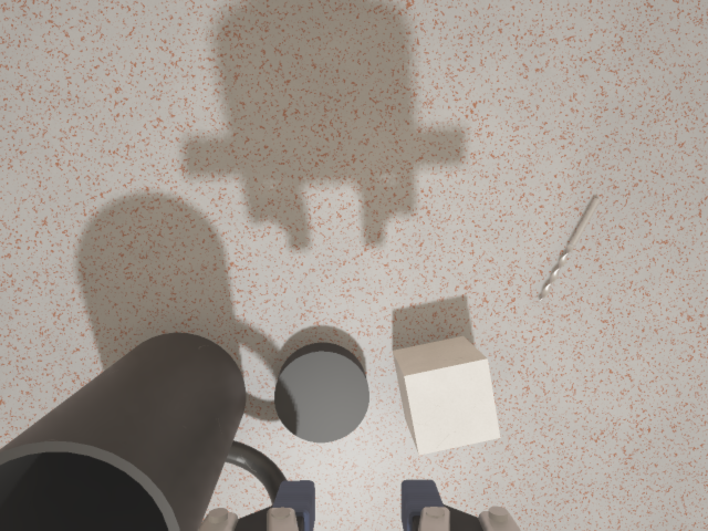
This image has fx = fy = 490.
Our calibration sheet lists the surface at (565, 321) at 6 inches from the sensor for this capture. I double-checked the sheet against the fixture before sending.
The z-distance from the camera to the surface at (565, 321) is 6 inches.
